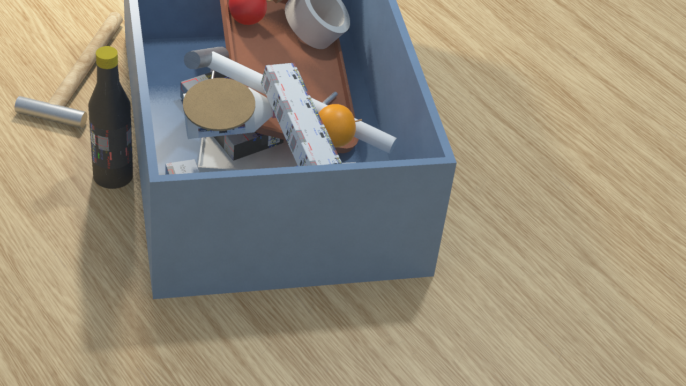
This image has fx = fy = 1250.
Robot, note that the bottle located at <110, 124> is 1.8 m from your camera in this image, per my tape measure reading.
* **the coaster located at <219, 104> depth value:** 1.8 m
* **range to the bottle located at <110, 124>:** 1.8 m
